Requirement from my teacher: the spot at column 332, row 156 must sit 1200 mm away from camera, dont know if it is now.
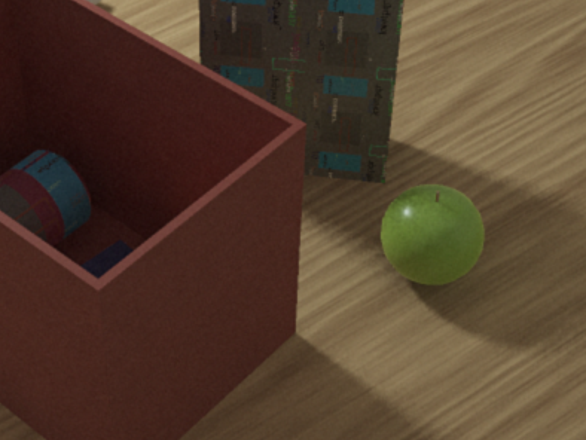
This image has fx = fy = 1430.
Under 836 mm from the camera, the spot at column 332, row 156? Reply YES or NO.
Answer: NO
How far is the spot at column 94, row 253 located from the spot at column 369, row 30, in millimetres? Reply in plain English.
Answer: That's roughly 290 mm.
